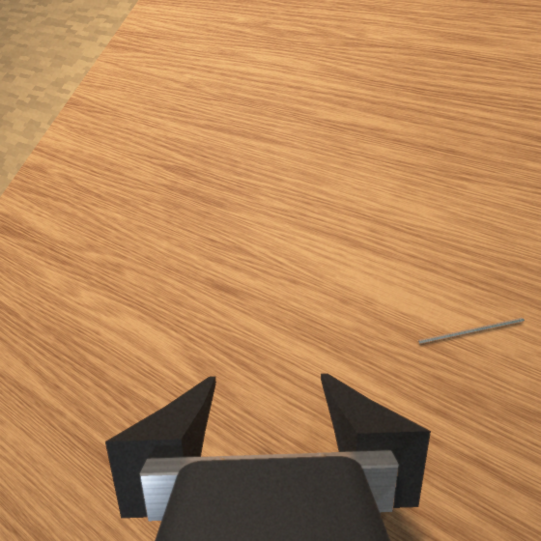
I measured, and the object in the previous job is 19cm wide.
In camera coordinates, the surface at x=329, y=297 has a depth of 21cm.
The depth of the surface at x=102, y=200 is 29cm.
